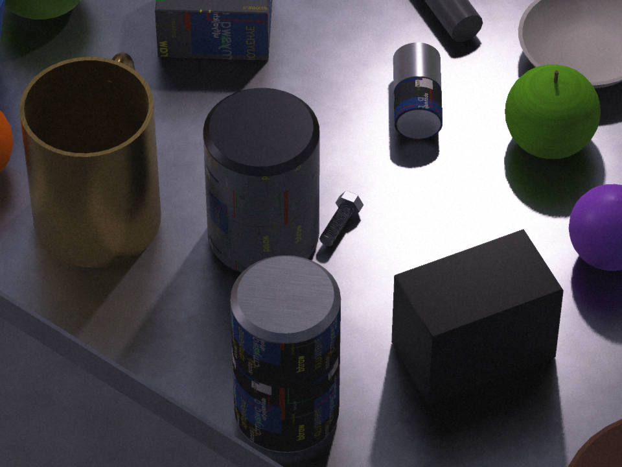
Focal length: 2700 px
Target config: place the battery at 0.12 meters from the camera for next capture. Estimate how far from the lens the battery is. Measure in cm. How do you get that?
True span ≈ 3.2 cm
Edges: (394, 92), (441, 90)
Span in the image = √((441 - 394)² + (92 - 90)²) = 47 px
Depth = focal length · true span / span in the image = 2700 · 3.2 / 47 = 183.8 cm
